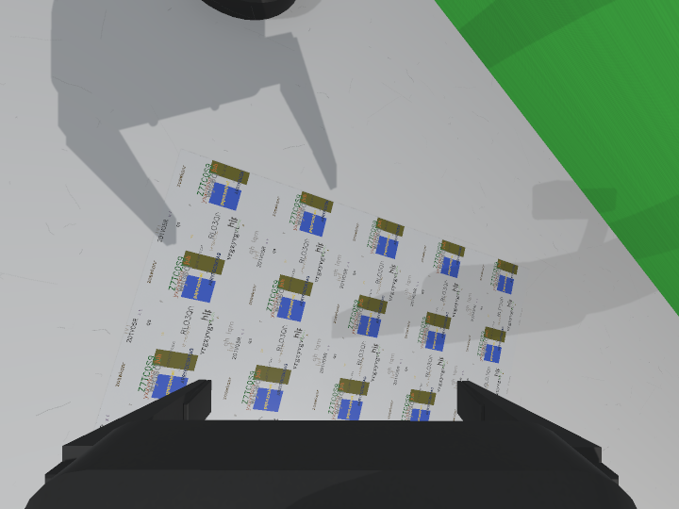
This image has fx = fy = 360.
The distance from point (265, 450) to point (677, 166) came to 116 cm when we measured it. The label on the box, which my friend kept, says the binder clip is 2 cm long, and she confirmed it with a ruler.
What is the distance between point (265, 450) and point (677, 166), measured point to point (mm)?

1160 millimetres.

